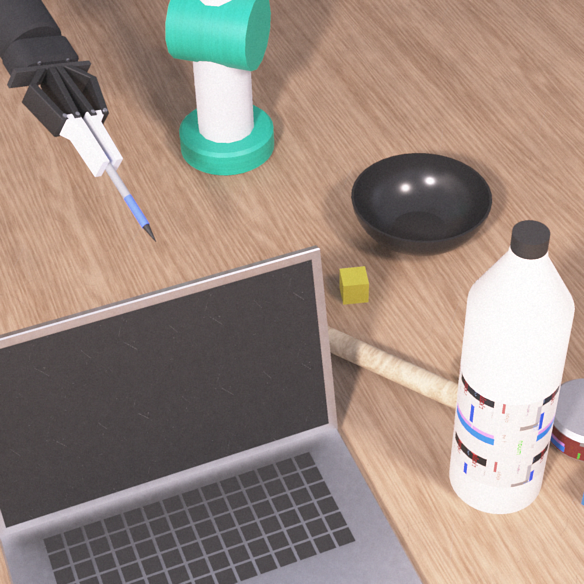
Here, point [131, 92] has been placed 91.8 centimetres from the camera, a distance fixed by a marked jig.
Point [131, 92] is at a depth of 91.8 centimetres.
